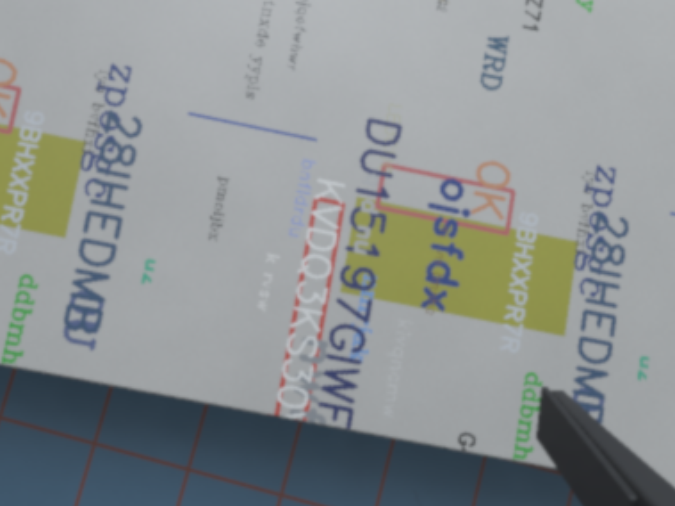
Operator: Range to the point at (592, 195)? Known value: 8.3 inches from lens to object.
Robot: That's 8.3 inches.
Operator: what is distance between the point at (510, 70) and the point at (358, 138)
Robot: Straight line: 1.5 inches.
